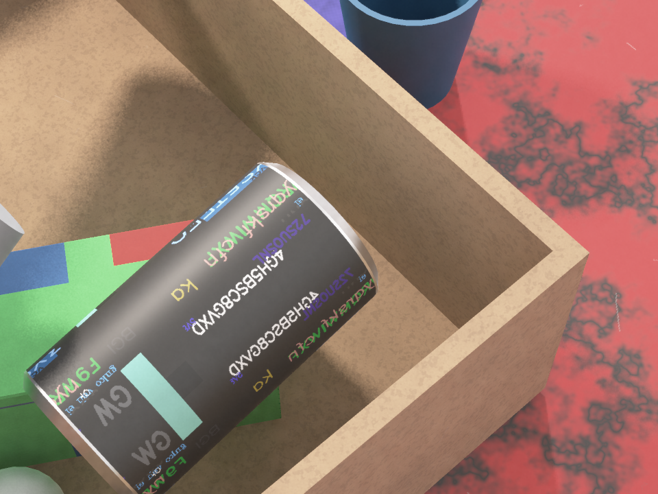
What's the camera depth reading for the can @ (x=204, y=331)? 466 millimeters
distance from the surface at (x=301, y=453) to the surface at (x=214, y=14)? 198 millimeters
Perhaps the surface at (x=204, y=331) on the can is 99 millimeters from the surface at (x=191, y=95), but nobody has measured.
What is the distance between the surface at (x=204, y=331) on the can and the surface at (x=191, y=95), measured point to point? 233 millimeters
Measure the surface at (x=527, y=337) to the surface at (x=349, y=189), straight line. 130 millimeters
